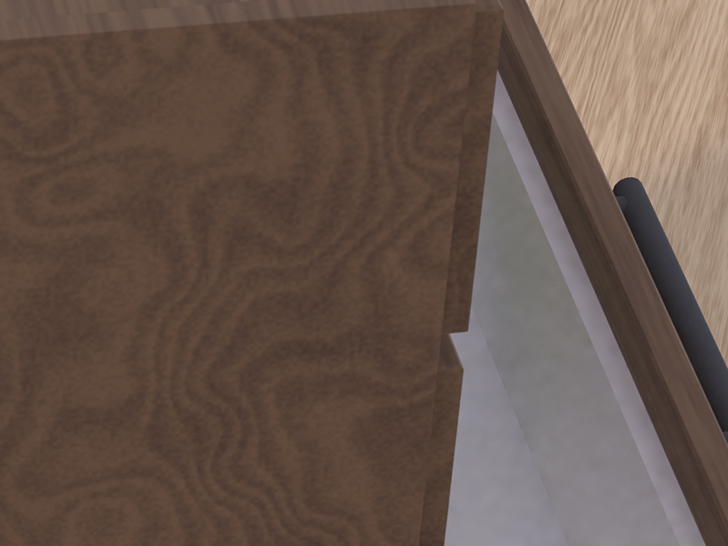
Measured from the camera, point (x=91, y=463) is 119 cm away.
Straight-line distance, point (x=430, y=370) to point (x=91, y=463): 9.3 cm.
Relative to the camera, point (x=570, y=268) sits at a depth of 148.1 cm.
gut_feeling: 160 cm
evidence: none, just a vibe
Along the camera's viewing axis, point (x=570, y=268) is 148.1 cm out.
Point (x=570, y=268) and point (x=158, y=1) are 38.9 cm apart.
